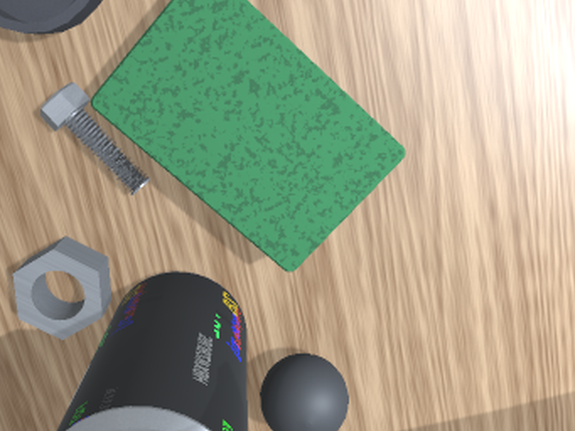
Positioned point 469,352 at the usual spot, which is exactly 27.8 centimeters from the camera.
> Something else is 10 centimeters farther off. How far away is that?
37.8 centimeters
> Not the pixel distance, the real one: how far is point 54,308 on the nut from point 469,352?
around 18.2 centimeters
